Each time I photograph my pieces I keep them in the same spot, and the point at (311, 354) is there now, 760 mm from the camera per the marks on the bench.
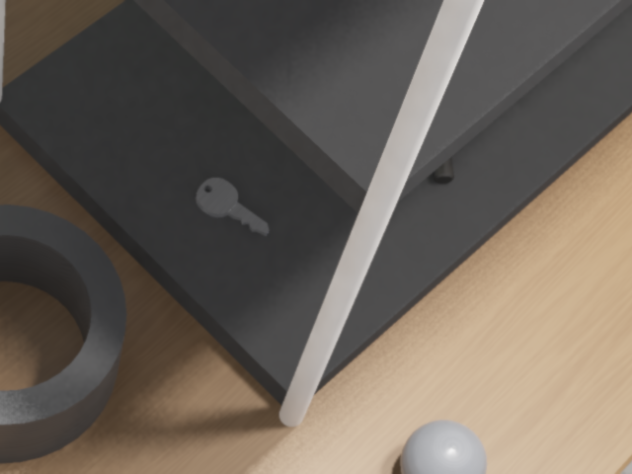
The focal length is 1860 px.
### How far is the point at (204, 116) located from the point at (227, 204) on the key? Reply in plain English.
50 mm

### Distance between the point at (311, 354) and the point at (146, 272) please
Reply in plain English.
It comes to 121 mm.

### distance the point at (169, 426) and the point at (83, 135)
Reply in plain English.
143 mm

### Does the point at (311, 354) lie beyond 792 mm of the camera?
No.

